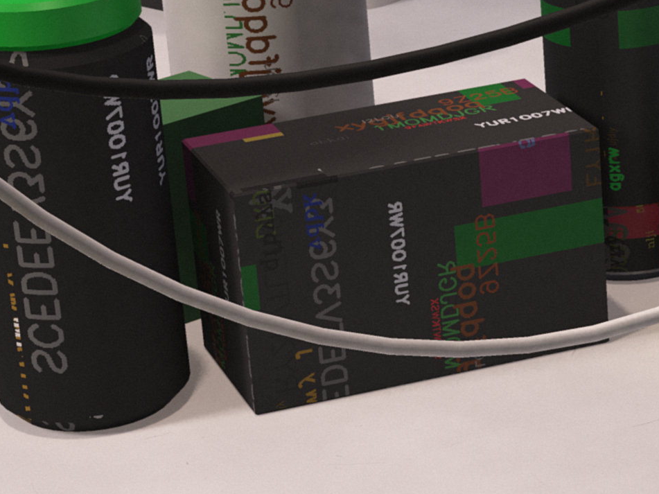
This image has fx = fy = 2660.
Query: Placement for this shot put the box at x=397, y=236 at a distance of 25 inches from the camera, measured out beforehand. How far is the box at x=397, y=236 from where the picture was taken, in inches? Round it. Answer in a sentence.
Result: In camera coordinates, the box at x=397, y=236 has a depth of 25 inches.
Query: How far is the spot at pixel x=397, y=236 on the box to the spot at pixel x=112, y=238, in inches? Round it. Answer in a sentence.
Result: The vector from the spot at pixel x=397, y=236 on the box to the spot at pixel x=112, y=238 has a length of 3 inches.
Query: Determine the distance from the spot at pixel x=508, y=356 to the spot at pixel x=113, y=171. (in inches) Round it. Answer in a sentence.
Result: From the spot at pixel x=508, y=356 to the spot at pixel x=113, y=171 it is 4 inches.
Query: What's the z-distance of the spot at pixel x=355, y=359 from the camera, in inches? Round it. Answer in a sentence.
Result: The distance from the camera to the spot at pixel x=355, y=359 is 25 inches.
